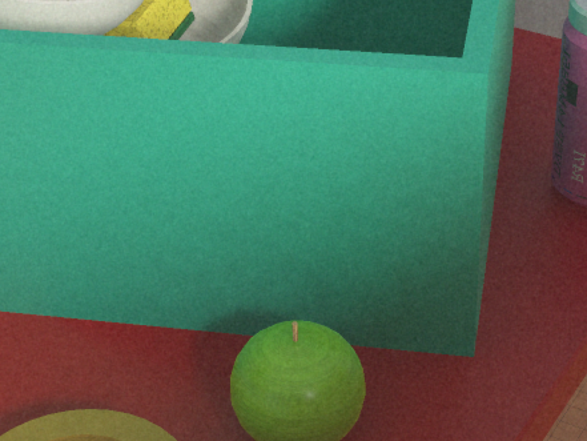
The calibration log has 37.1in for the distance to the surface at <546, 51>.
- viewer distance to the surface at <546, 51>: 37.1in
